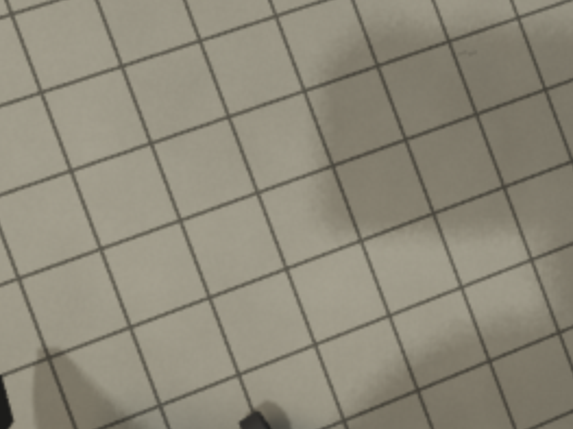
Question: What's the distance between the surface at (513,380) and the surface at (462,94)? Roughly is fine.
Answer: ~0.06 m

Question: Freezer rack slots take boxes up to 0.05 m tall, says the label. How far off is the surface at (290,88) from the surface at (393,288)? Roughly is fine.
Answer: About 0.05 m, straight-line.

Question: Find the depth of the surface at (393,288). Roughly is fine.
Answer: Close to 0.12 m.

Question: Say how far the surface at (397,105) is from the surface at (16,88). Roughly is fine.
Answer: About 0.08 m apart.

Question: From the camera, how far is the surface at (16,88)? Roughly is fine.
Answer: The camera is 0.12 m from the surface at (16,88).

